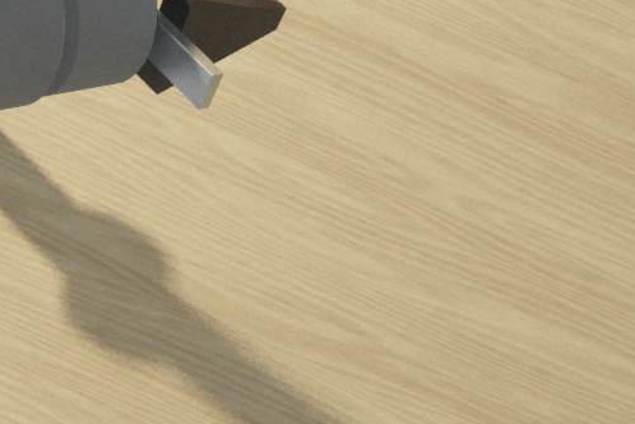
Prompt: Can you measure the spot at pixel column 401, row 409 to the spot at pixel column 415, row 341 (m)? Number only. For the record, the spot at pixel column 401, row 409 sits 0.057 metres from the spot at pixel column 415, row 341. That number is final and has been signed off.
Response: 0.057

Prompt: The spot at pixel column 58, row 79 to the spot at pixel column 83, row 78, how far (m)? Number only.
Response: 0.009

